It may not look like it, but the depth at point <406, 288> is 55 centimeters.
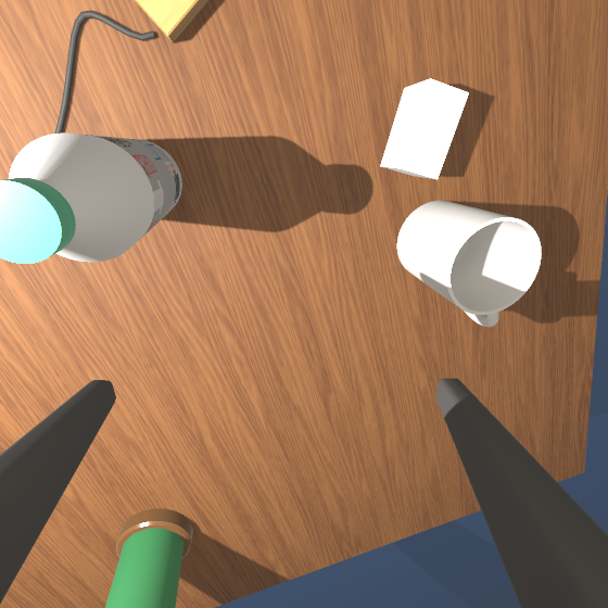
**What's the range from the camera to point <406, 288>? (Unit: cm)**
55

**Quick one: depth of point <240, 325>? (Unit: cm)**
52.7

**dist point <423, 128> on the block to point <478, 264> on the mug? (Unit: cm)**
20.4

